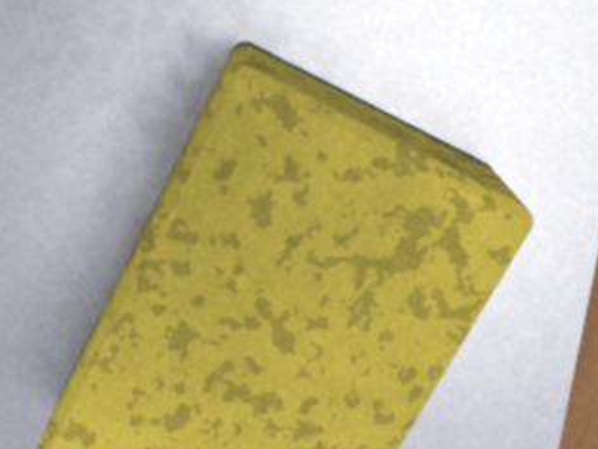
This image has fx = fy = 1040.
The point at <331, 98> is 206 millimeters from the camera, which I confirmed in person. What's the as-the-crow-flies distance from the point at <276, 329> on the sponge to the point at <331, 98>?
I get 47 millimeters.
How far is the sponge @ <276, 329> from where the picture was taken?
Depth: 203 millimeters.
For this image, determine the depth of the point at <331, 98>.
According to the information above, 206 millimeters.
